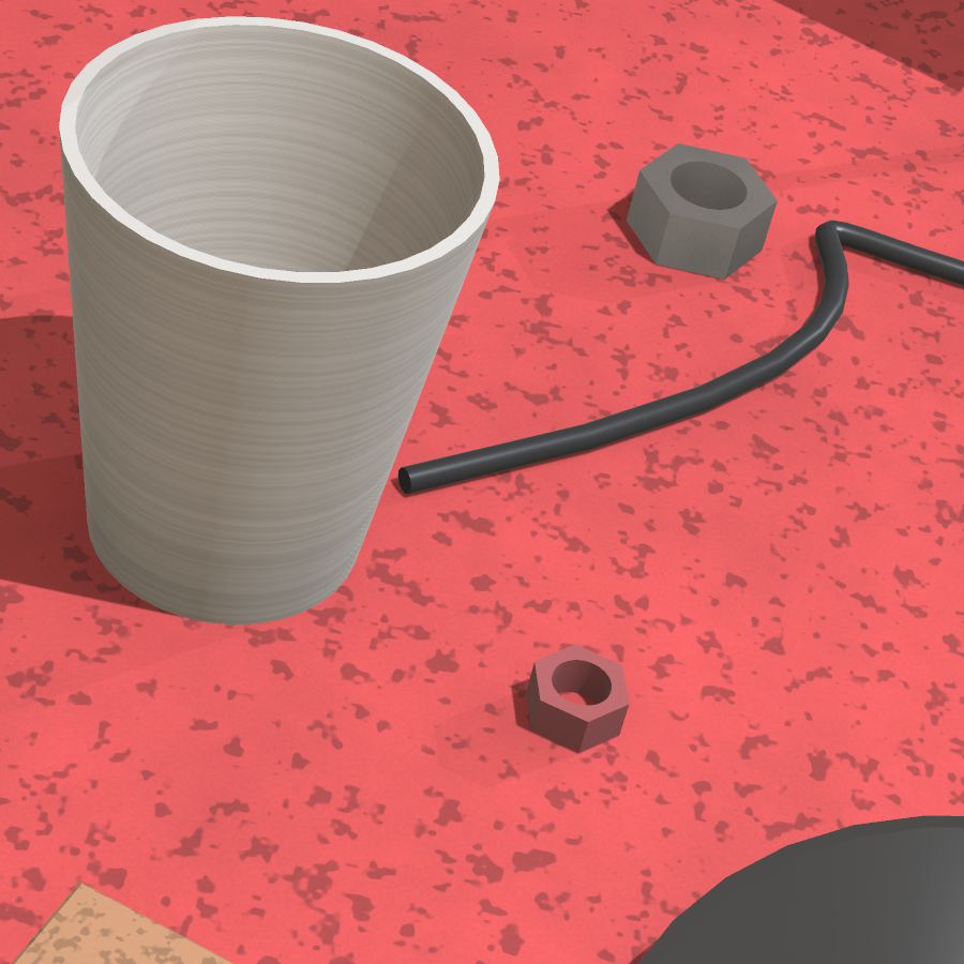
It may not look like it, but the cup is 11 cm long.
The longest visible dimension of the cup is 11 cm.
